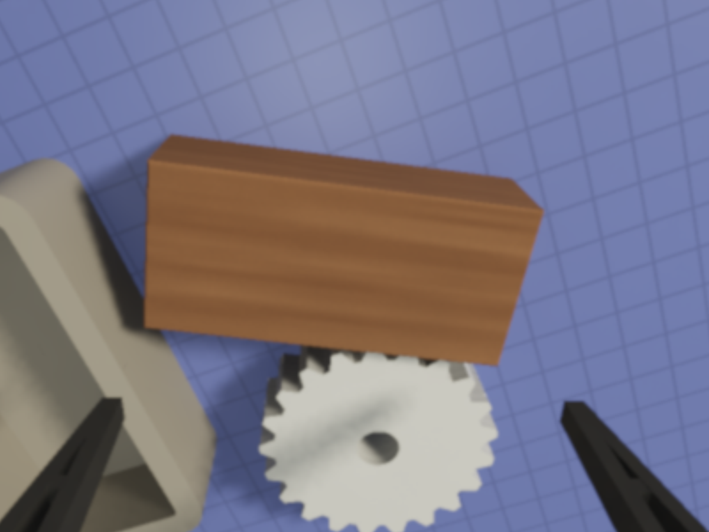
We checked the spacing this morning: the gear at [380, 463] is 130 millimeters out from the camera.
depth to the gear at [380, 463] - 130 millimeters.
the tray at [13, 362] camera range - 127 millimeters.
